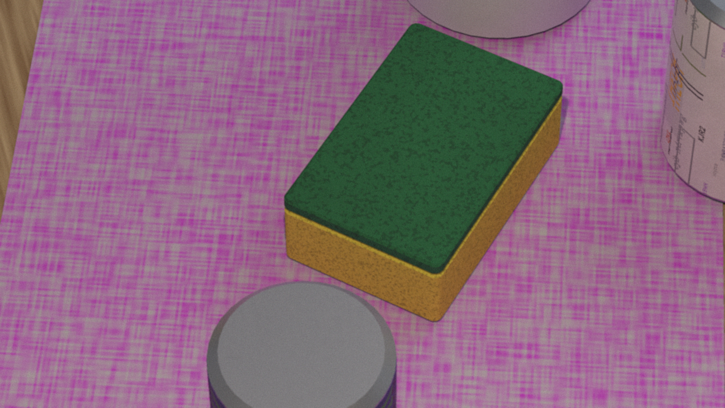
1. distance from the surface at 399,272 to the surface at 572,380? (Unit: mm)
around 81 millimeters
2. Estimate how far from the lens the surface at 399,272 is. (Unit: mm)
around 1114 millimeters
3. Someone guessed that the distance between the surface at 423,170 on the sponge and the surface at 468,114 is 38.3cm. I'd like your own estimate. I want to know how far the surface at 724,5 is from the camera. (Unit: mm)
around 1086 millimeters
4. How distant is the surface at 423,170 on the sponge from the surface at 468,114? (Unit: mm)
around 35 millimeters
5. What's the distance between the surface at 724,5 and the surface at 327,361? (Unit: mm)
around 233 millimeters
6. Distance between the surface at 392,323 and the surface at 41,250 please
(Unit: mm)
around 149 millimeters
